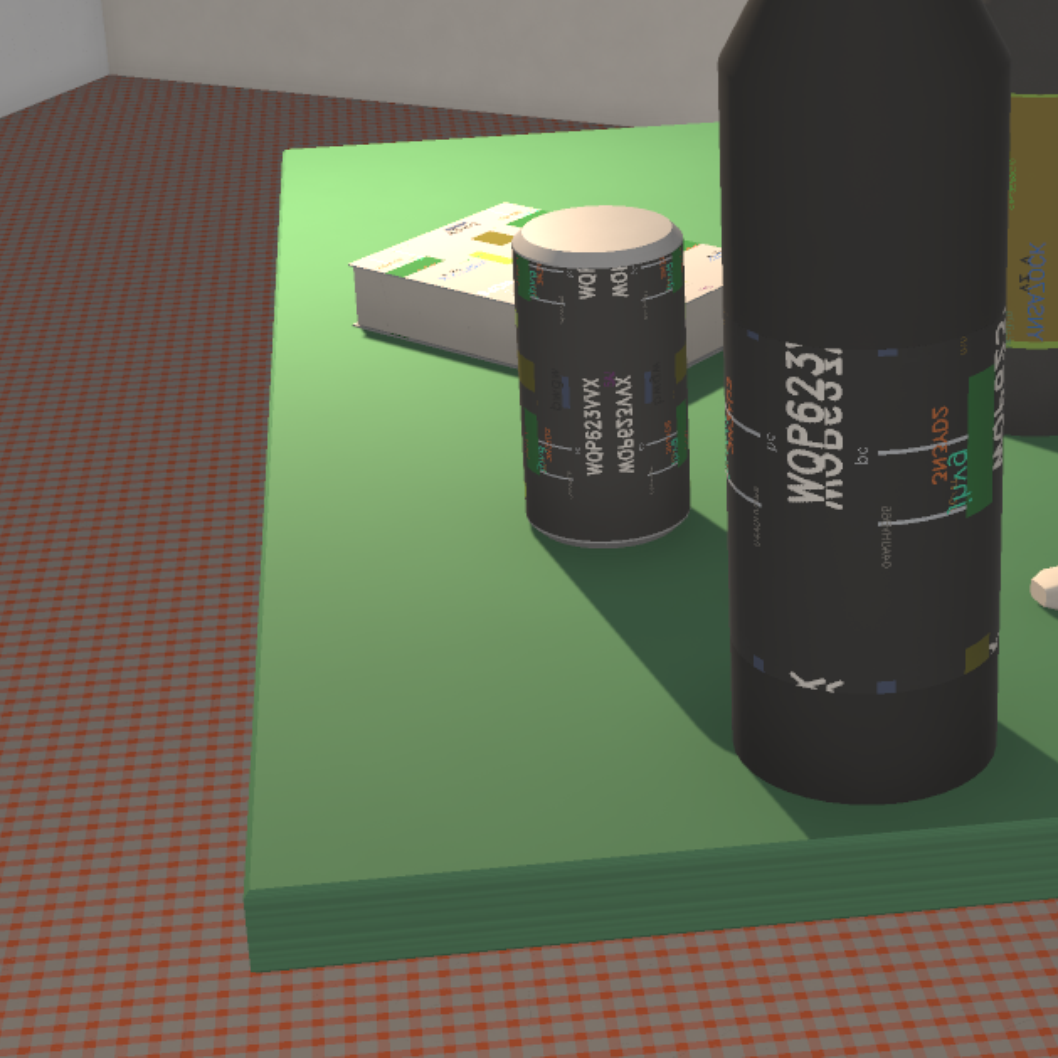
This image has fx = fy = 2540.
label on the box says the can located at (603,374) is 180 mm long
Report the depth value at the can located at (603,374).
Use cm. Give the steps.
Real size ≈ 18.0 cm (from the question)
Edge pixels: (596, 205), (606, 547)
Size in the image = √((606 - 596)² + (547 - 205)²) = 342 px
Distance = focal length × real size / size in the image = 2540 × 18.0 / 342 = 133.7 cm
